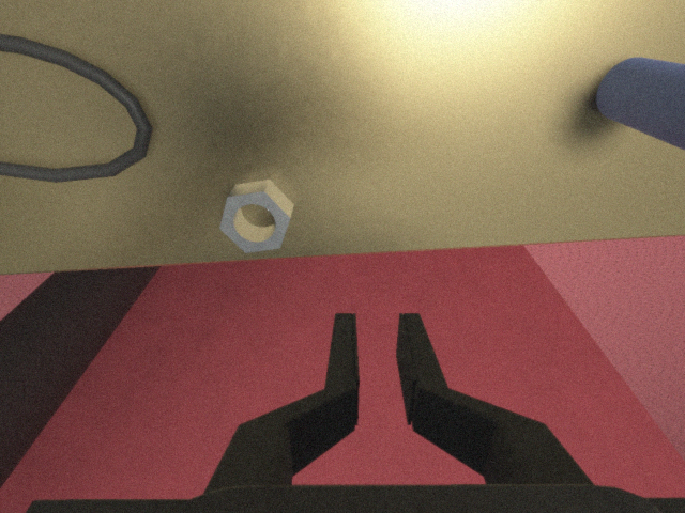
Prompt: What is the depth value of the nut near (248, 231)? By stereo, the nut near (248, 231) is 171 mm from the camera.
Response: 171 mm

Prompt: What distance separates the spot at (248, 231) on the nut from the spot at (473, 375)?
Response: 453 mm

